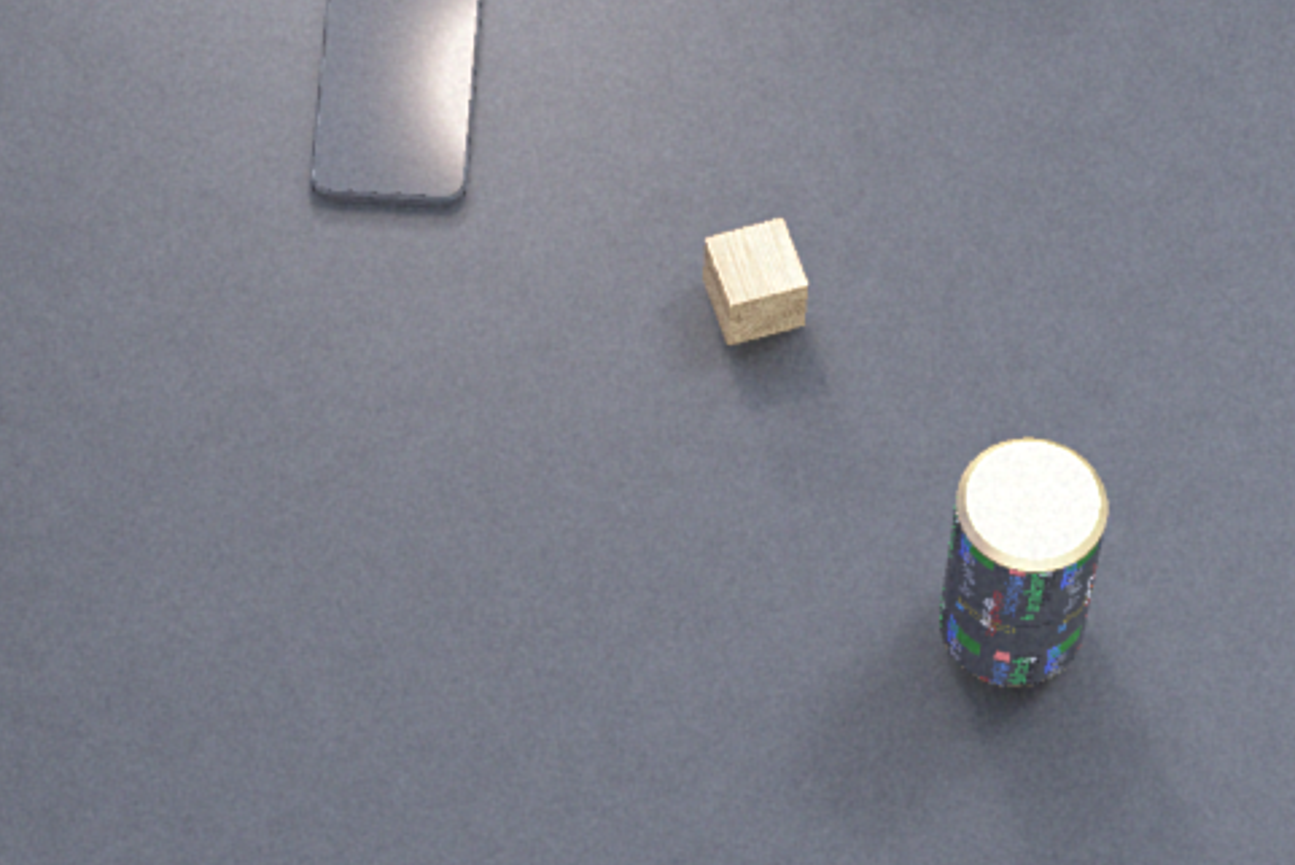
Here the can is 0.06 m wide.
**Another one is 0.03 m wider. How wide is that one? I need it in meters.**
0.09 m.

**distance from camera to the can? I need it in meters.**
Approximately 2.24 m.

